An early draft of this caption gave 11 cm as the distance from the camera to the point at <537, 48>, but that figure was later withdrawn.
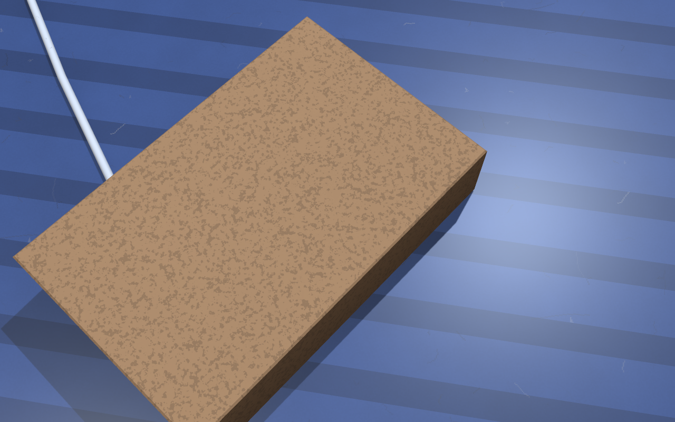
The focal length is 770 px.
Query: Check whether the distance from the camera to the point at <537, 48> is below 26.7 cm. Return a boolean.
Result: False
